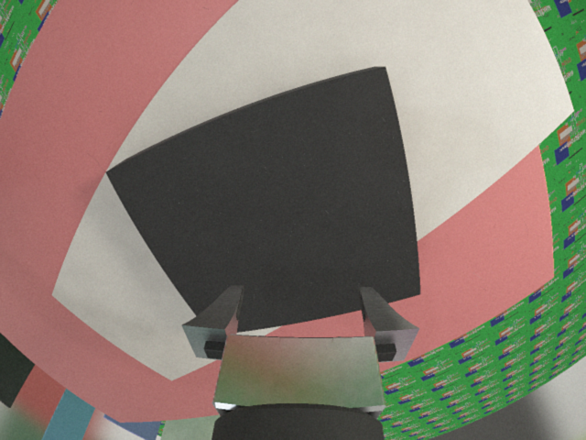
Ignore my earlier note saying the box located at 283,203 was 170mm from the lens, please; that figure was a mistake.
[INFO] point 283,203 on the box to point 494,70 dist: 193mm
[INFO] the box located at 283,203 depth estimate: 192mm
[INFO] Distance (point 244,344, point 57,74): 268mm
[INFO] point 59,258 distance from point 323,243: 326mm
